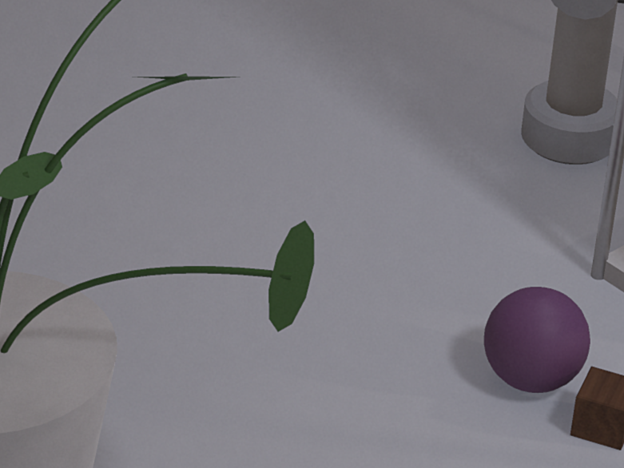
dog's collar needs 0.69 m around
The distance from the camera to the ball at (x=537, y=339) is 1.33 m.
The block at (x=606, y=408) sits 1.32 m from the camera.
